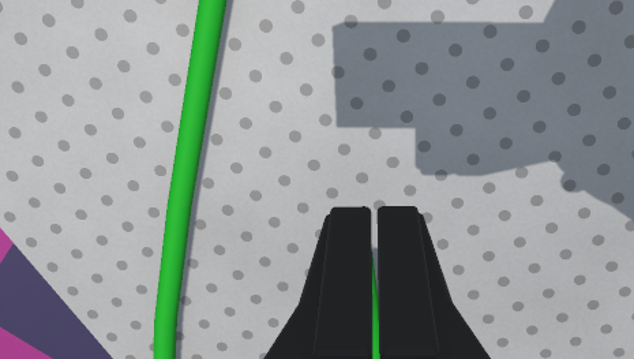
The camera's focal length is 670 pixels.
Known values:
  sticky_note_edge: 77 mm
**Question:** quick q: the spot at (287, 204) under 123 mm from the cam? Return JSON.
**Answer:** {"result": false}

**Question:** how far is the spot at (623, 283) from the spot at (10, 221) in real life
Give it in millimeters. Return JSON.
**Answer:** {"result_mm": 149}

